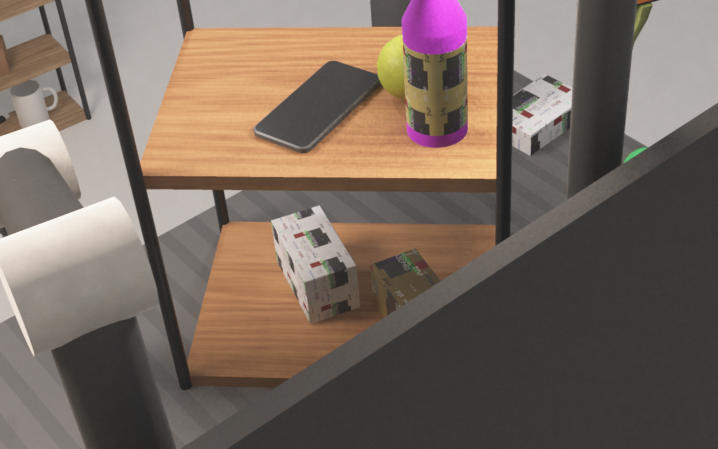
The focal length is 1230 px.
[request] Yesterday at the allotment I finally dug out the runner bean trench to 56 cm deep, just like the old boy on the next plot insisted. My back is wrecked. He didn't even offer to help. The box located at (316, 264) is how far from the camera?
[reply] 145 cm
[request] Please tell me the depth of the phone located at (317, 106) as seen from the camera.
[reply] 128 cm
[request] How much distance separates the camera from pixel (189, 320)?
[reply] 152 cm
